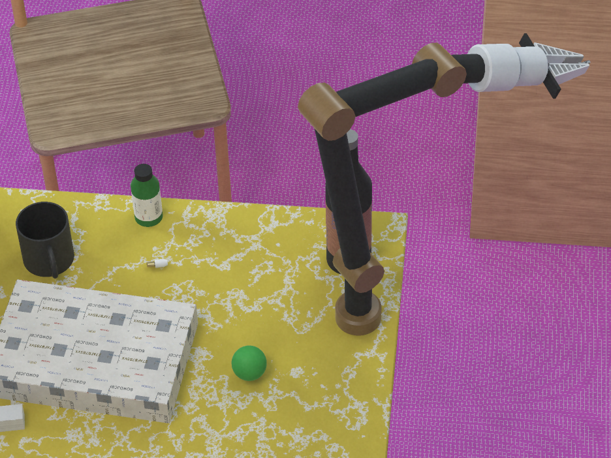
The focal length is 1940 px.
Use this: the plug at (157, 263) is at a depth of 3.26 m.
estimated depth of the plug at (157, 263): 3.26 m
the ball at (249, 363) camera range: 3.07 m
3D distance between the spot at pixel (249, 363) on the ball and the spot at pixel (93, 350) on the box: 0.25 m
